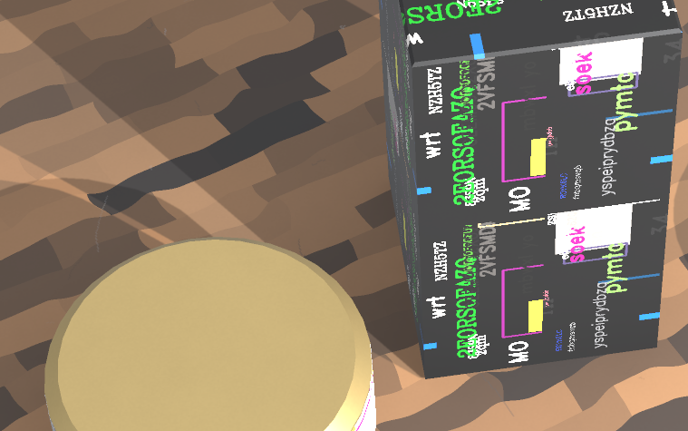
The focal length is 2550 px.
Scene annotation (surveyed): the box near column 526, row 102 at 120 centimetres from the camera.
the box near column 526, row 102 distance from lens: 120 centimetres
